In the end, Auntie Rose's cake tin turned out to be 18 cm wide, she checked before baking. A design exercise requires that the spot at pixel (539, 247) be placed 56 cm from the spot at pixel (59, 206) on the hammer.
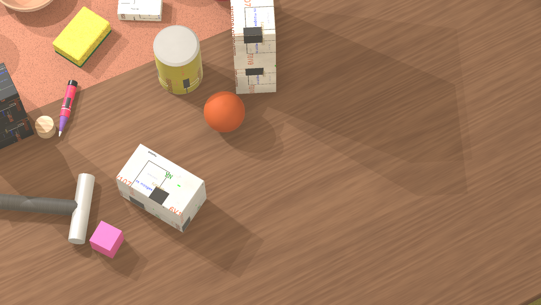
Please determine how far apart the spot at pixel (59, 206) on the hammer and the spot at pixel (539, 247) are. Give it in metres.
0.76
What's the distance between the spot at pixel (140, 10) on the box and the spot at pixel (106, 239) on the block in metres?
0.41
